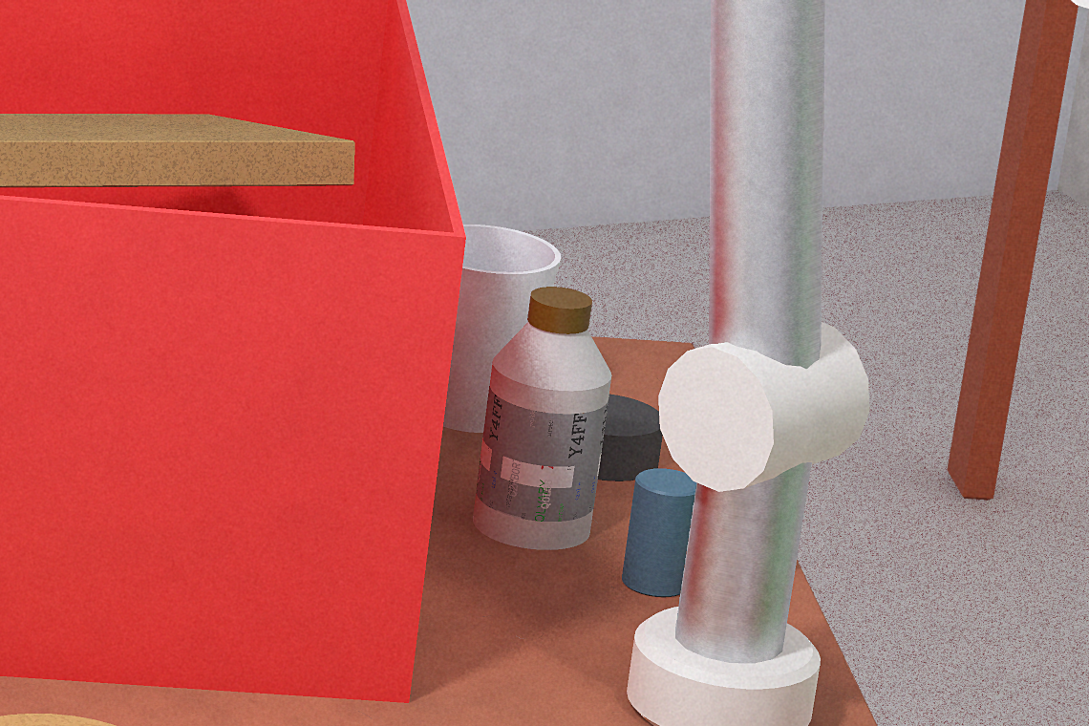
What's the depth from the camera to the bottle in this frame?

About 6.8 ft from the camera.

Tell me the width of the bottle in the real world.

I'd say 0.2 ft.

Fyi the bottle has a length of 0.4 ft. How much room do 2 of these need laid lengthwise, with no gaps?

Going by the figure you gave, it's 0.8 ft.

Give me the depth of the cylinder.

That's 6.4 ft.

